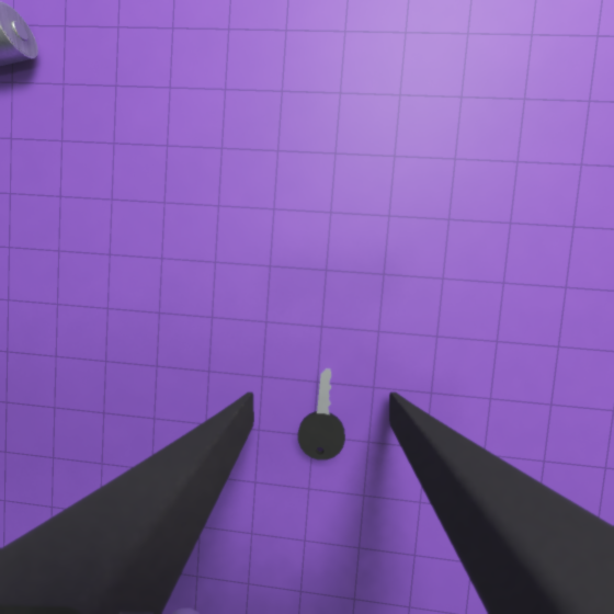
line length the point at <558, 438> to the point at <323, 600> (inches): 6
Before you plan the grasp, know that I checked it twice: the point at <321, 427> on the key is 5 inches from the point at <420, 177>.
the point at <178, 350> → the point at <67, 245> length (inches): 3
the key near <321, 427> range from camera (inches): 6
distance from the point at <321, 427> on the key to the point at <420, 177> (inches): 5
